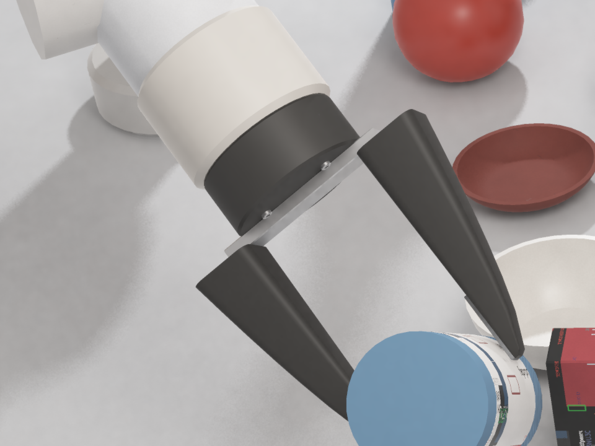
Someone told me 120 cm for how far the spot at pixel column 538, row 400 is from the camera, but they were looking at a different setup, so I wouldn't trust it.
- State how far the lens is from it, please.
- 101.3 cm
